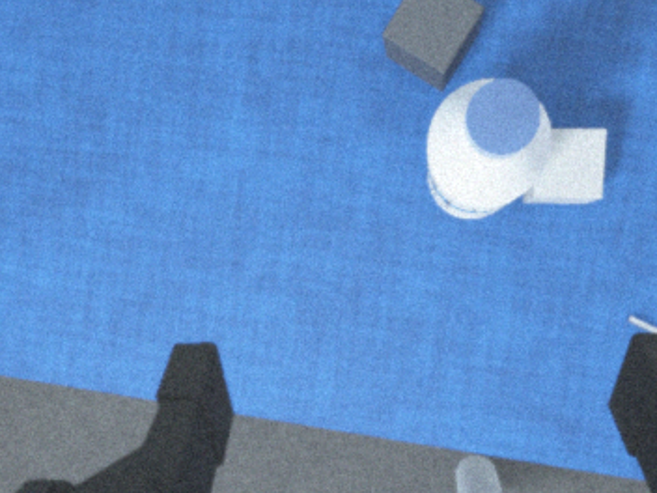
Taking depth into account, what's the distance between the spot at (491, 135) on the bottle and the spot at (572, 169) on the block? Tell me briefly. Around 15.3 centimeters.
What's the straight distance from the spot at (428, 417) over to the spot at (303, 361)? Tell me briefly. Just about 10.2 centimeters.
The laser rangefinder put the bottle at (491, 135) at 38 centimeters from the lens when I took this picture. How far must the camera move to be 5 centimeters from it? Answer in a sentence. That comes to 33 centimeters.
